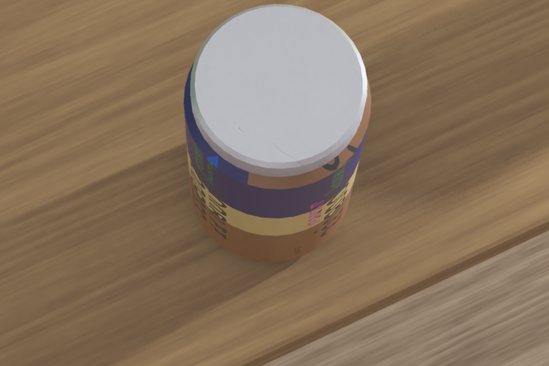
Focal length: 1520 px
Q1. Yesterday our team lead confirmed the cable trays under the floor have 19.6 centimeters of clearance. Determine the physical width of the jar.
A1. 8.1 centimeters.

